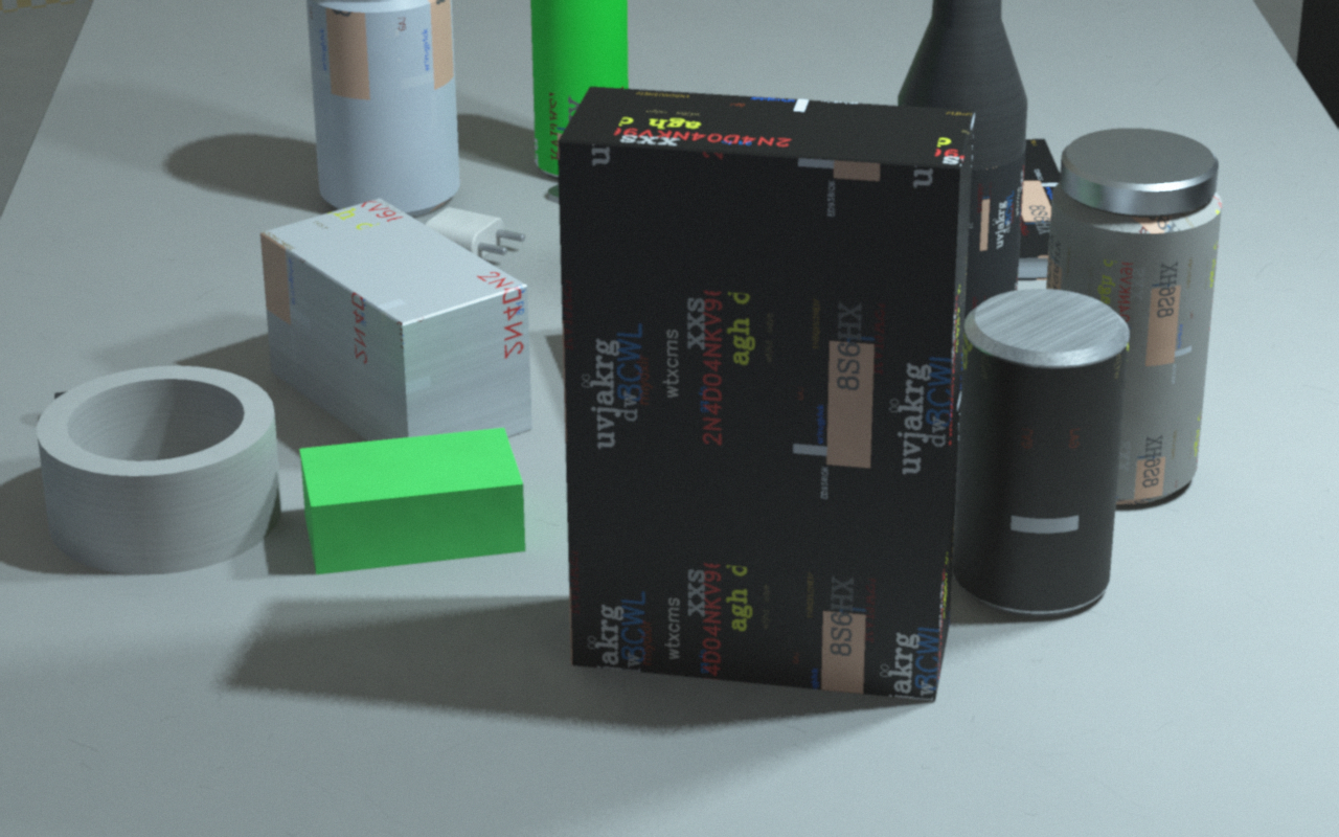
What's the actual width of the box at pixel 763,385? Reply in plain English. Looks like 5.9 inches.
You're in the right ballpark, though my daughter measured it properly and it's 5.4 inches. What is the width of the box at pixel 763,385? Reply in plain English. 5.4 inches wide.
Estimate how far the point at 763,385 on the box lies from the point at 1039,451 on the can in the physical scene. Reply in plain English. It comes to 4.8 inches.
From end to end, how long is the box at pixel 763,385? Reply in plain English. 8.4 inches end to end.
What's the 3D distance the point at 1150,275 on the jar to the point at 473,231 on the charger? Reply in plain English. 15.1 inches
